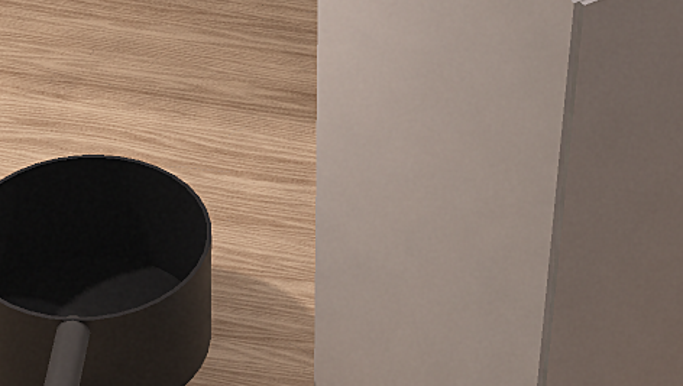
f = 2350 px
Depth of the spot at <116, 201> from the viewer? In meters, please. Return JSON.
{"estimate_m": 1.671}
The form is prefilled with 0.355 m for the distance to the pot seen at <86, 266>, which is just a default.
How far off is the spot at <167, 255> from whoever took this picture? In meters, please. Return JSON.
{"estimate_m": 1.681}
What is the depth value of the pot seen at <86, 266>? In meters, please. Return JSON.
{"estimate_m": 1.695}
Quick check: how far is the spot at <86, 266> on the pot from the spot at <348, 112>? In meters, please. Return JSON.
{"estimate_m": 0.358}
